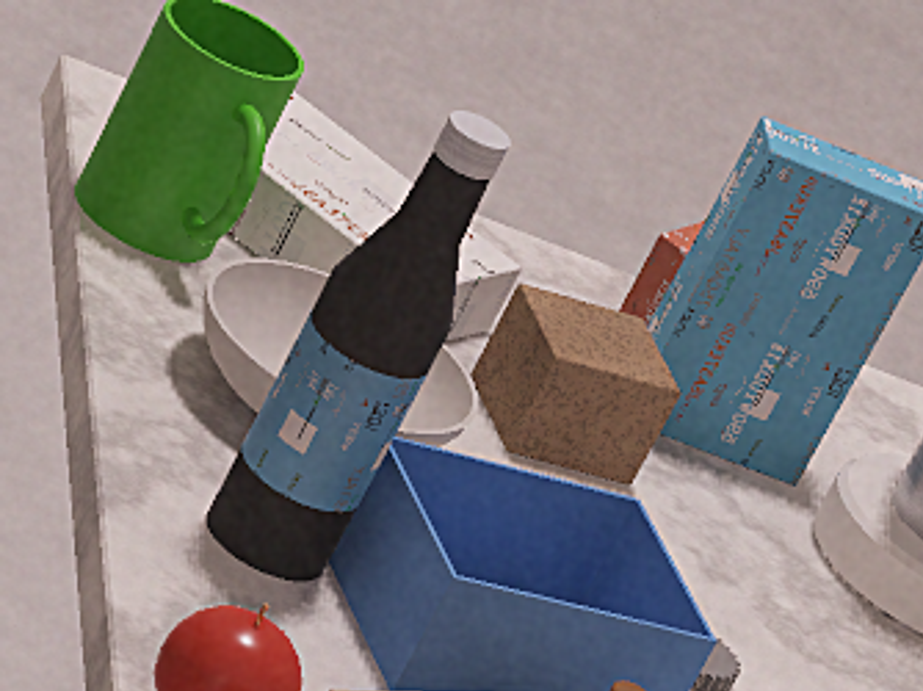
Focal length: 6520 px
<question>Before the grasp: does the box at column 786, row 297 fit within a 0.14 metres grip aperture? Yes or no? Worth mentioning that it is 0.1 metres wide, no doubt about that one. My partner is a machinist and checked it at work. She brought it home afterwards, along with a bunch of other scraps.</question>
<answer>Yes</answer>
